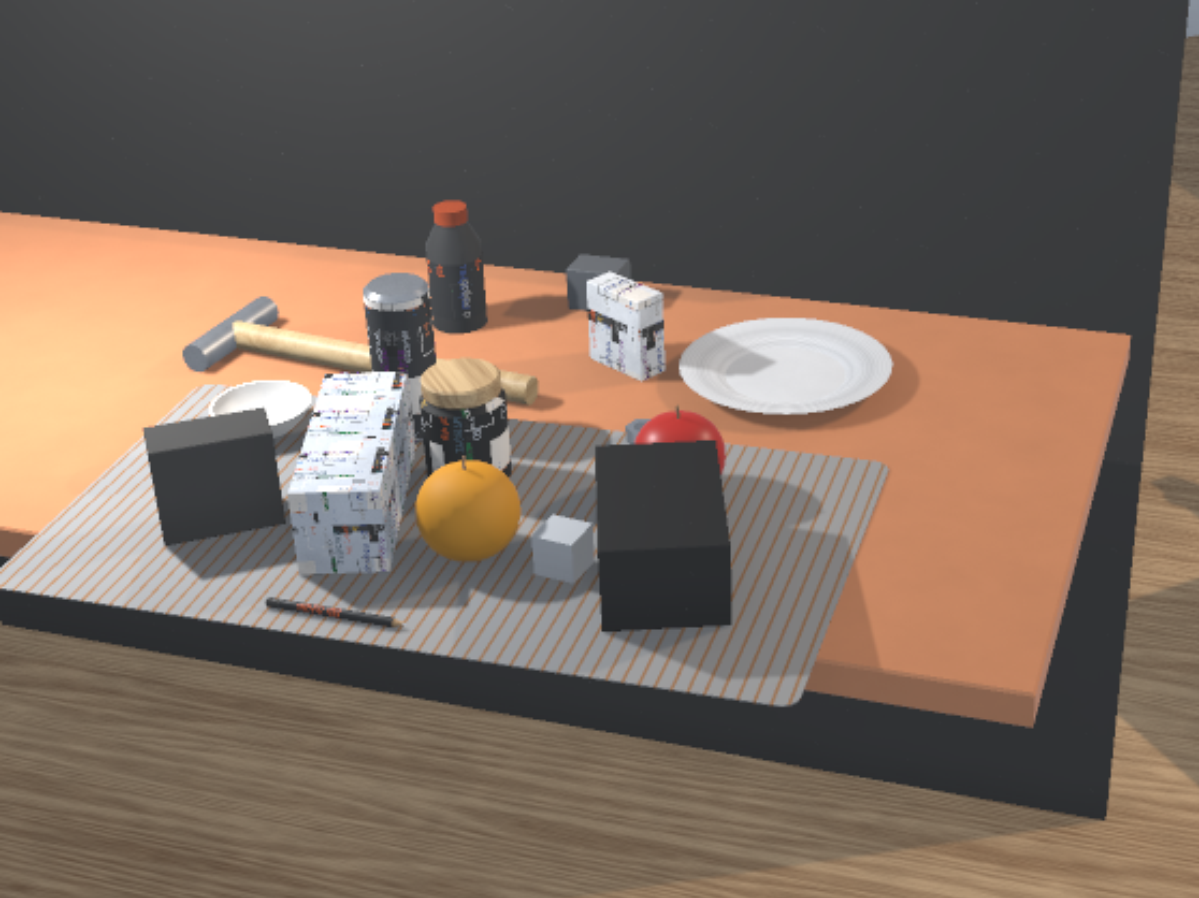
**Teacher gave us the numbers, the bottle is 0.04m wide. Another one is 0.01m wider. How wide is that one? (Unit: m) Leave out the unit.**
0.05

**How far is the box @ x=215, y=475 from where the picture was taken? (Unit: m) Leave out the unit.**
1.15

